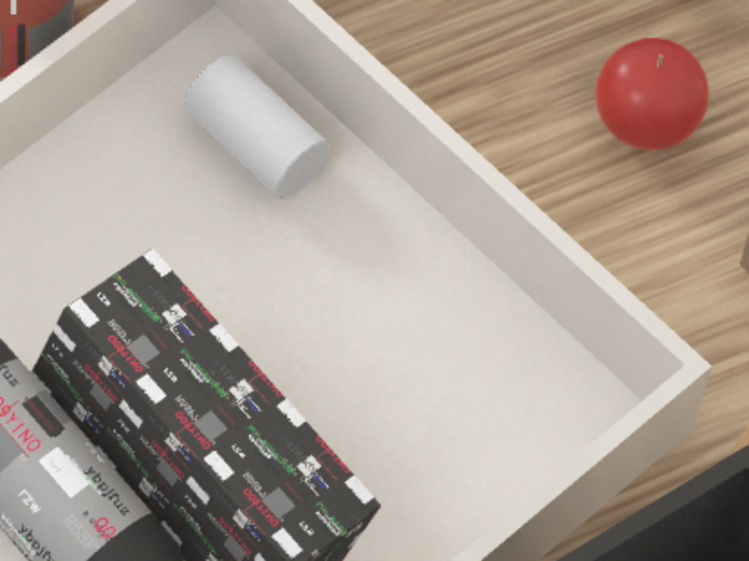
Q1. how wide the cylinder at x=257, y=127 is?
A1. 4 cm

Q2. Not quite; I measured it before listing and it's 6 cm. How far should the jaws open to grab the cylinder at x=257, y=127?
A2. 6 cm

